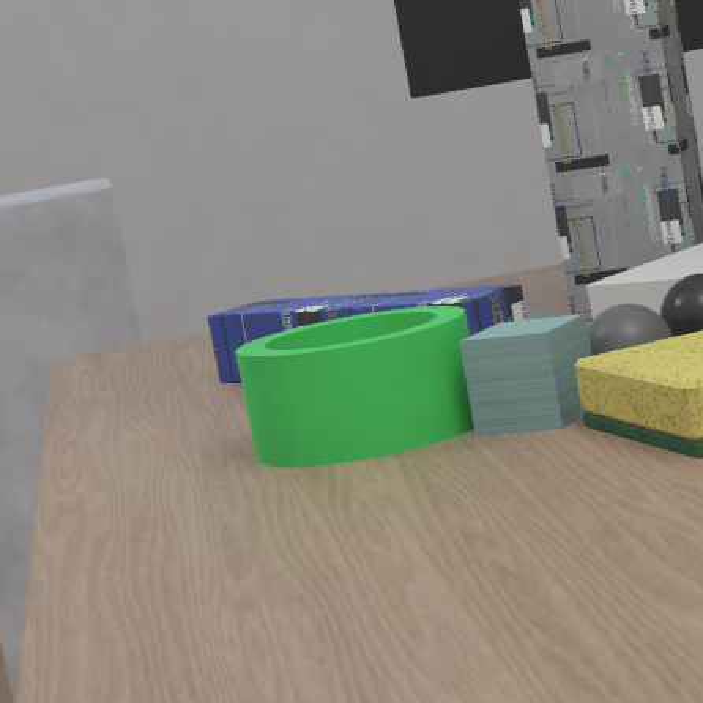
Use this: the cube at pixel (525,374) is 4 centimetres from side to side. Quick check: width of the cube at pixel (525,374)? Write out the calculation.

Real span = 4.0 cm (from the question)
So the width is 4.0 cm.
